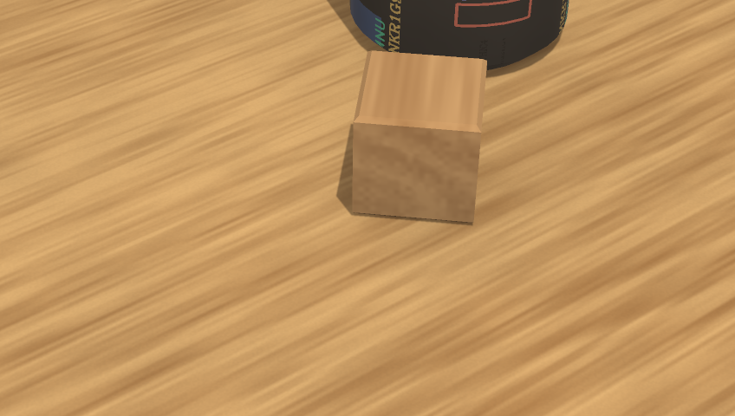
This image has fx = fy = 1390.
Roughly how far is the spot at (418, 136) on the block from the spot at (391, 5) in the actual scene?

75 mm

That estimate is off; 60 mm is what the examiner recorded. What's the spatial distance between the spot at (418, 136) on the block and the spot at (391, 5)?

60 mm

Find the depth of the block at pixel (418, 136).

288 mm

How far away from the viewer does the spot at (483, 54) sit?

339 mm

